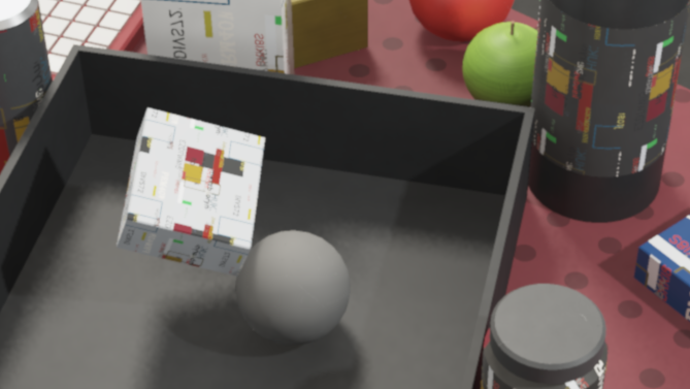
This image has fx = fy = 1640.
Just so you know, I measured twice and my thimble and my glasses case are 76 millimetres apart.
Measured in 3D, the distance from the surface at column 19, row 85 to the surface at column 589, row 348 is 405 millimetres.
